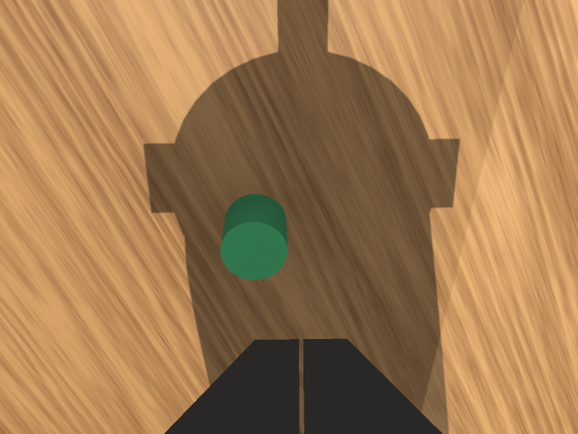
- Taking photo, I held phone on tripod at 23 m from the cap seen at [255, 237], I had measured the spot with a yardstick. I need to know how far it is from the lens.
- About 23cm, going by the photo. Is 23 m a typo?
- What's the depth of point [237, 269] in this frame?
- 23.6cm.
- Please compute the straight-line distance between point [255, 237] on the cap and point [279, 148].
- 3.3cm.
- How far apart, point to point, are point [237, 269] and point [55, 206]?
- 7.1cm.
